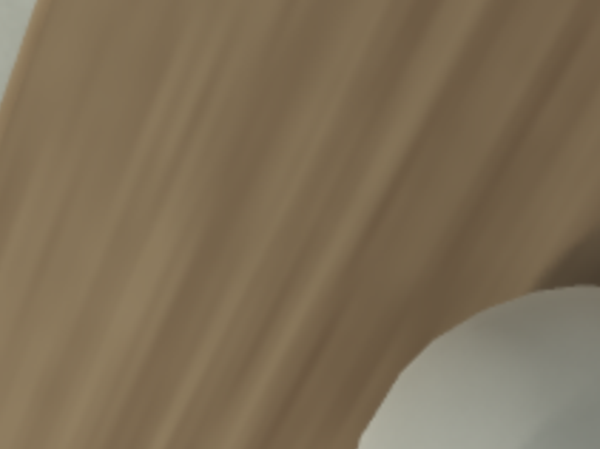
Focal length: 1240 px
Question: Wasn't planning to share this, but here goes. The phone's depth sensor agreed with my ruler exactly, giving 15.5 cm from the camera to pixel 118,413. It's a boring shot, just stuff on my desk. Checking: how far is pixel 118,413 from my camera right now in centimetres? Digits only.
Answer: 15.5

